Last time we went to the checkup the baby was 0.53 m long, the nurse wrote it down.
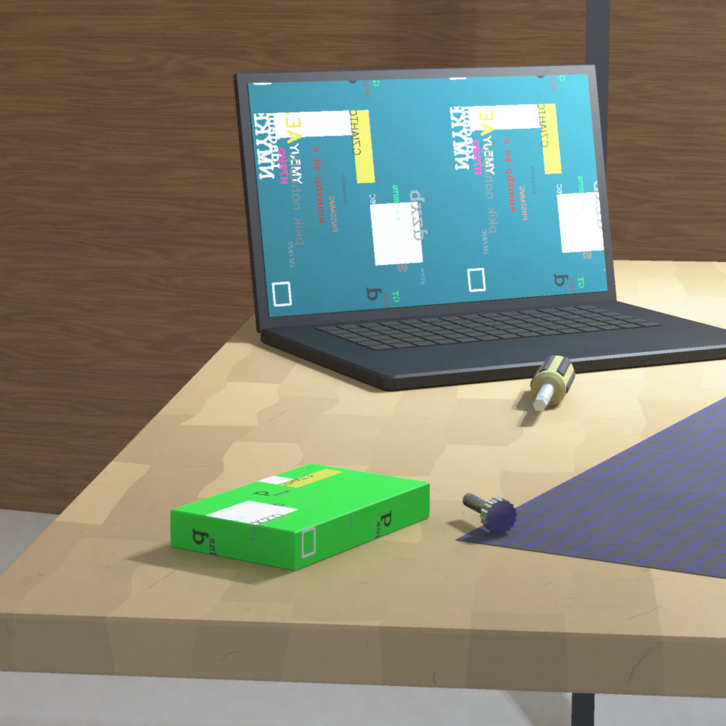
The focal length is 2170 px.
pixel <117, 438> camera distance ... 4.291 m
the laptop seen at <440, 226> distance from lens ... 1.844 m
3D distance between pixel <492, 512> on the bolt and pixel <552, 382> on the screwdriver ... 0.344 m
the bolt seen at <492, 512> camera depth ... 1.183 m
